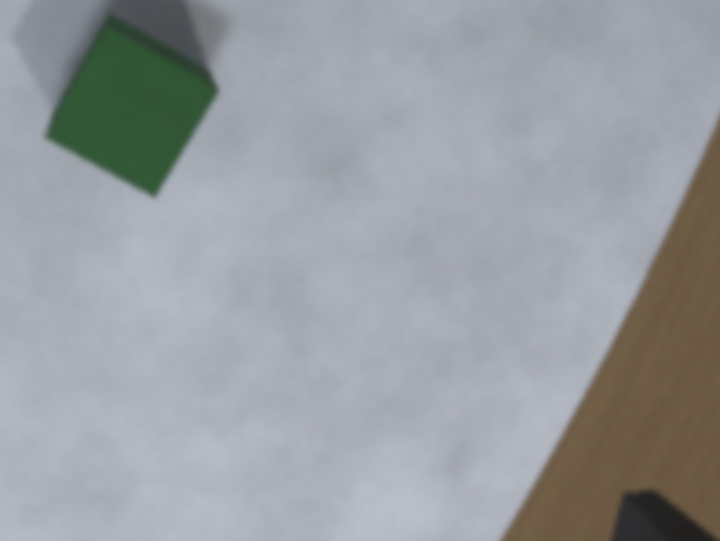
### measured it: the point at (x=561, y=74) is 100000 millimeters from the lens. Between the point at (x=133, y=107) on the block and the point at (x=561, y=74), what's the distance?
180 millimeters

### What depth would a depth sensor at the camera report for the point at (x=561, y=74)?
Roughly 428 millimeters. The 100000 millimeters figure must have the wrong number or unit.

